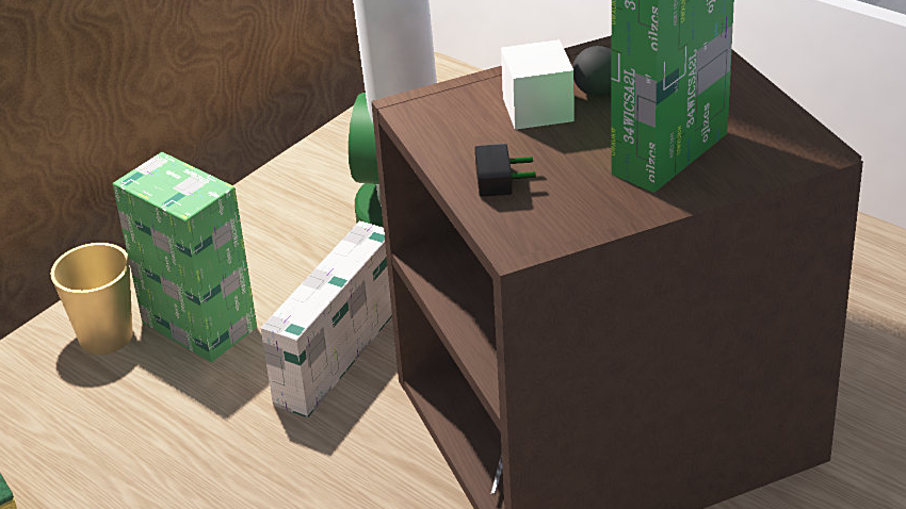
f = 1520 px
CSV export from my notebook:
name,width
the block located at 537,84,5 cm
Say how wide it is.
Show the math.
Real span ≈ 5.0 cm (as stated)
There's nothing to calculate: the width is 5.0 cm.
